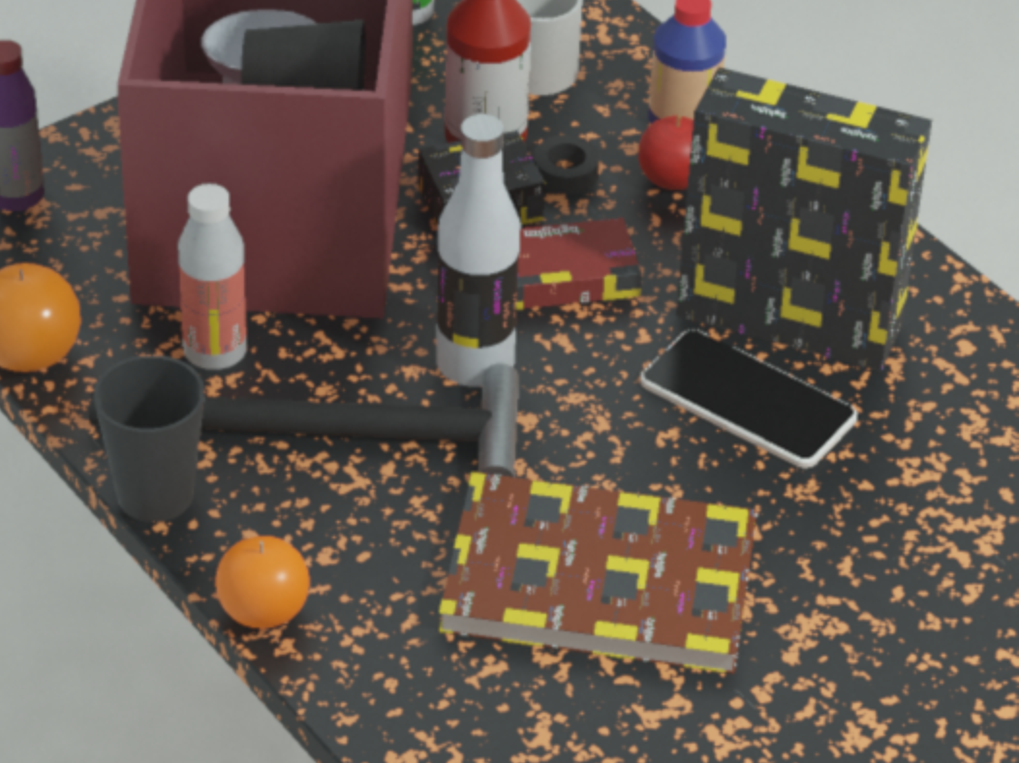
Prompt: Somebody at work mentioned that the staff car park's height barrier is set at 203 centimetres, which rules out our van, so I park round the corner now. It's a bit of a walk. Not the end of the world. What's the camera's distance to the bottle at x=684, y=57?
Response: 269 centimetres

